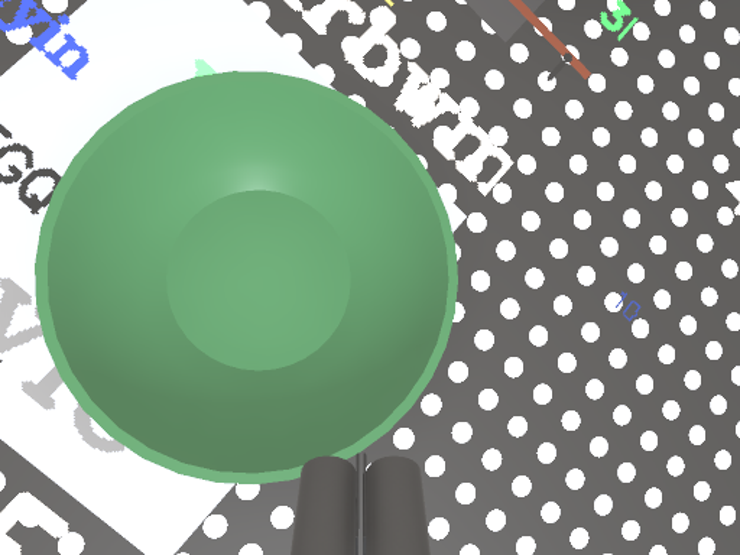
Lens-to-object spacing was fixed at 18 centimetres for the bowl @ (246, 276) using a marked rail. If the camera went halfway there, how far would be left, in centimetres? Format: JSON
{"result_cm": 9}
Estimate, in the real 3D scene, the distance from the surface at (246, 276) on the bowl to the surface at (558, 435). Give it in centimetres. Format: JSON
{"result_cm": 12.7}
